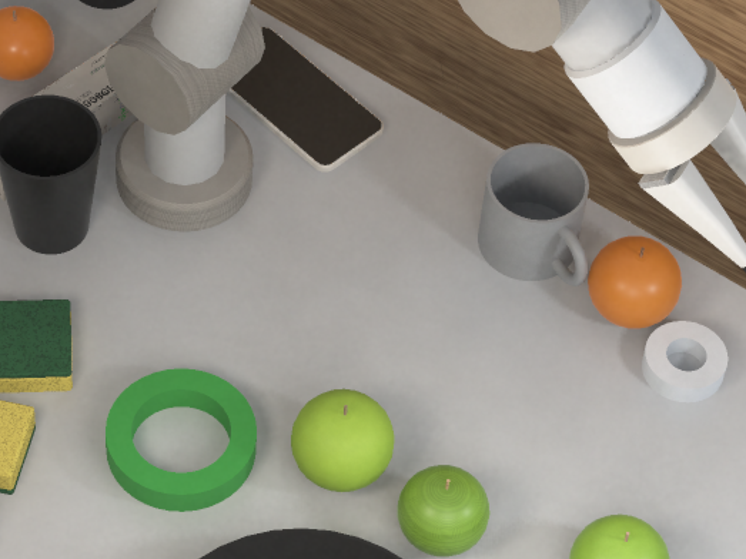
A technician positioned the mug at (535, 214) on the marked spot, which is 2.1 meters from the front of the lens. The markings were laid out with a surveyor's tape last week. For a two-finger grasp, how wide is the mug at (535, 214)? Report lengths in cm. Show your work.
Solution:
Depth = 210.0 cm, as given
Endpoints: (481, 213), (582, 215)
Apparent span = √((582 − 481)² + (215 − 213)²) = 101 px
Focal length ≈ 2650 px
Physical span = depth × apparent span ÷ focal length = 210.0 × 101 ÷ 2650 = 8.0 cm
